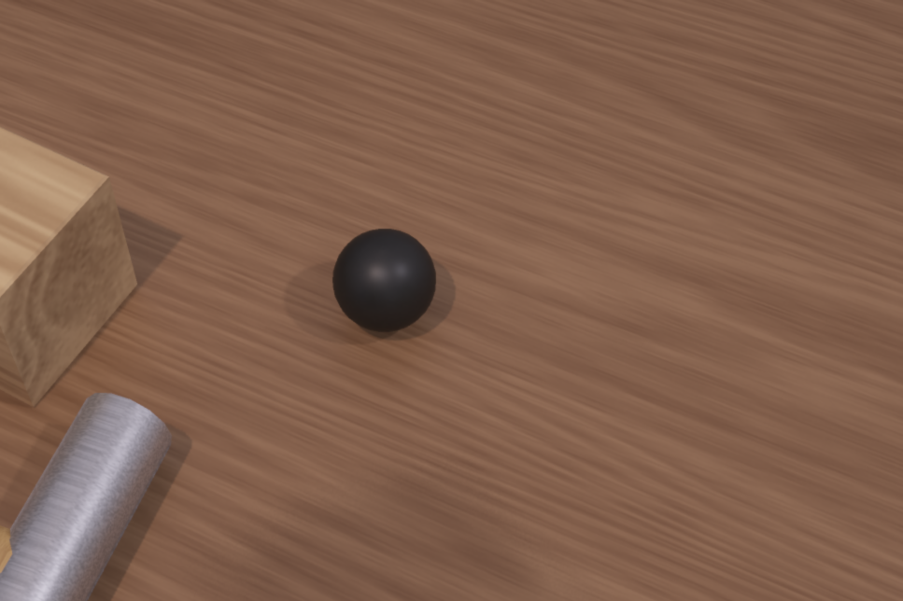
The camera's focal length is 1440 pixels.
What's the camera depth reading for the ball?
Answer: 16.2 inches.
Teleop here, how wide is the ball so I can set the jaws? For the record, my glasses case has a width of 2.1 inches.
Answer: 1.2 inches.
